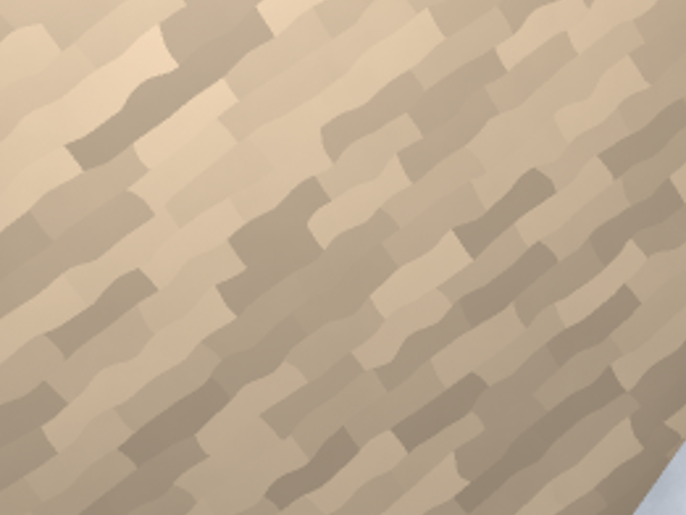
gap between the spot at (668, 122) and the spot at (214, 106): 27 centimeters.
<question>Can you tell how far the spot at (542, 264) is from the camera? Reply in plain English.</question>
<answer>Depth: 46 centimeters.</answer>
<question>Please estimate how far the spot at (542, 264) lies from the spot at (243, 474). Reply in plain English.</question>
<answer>Straight line: 21 centimeters.</answer>
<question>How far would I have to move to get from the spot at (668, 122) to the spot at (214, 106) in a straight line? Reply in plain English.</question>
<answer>The answer is 27 centimeters.</answer>
